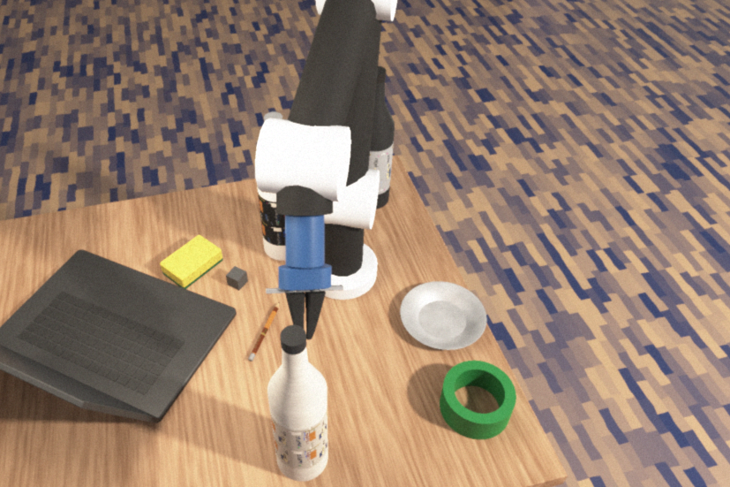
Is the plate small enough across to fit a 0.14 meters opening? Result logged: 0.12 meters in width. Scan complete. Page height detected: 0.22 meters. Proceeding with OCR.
yep
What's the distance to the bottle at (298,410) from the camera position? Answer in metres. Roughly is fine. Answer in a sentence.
The depth is 0.65 meters.
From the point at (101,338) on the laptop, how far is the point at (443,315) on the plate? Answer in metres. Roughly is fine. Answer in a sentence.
I get 0.48 meters.
